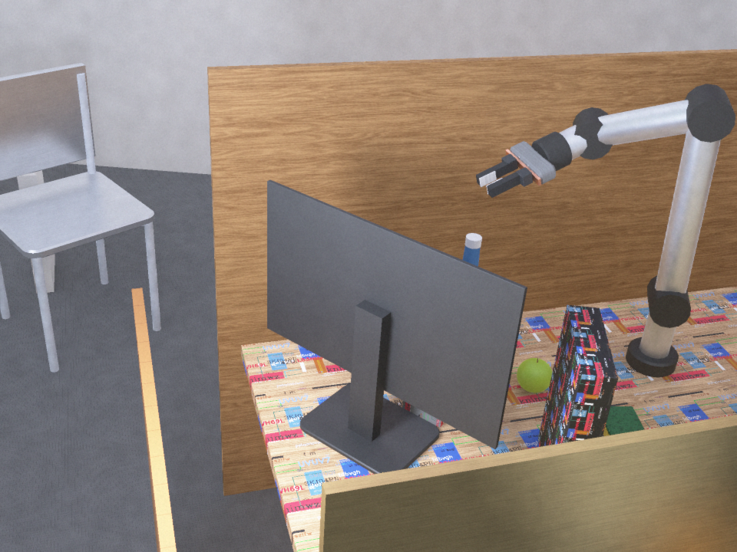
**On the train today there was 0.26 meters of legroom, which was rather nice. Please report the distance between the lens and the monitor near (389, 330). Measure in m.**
1.47 meters.

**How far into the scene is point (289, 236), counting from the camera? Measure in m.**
1.53 meters.

